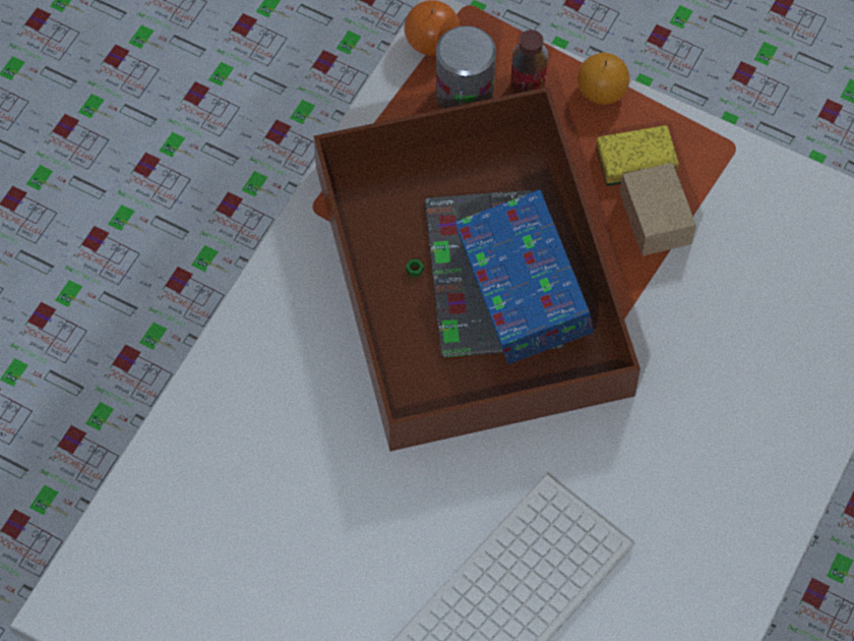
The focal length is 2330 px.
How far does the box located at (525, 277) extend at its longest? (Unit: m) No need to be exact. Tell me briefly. 0.2 metres, roughly.
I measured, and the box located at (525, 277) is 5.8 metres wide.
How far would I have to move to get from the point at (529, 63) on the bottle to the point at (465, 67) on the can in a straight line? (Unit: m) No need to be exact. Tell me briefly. About 0.1 metres, straight-line.
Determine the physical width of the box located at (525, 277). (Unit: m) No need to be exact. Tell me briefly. 5.8 metres can't be right. It looks like about 0.1 metres.
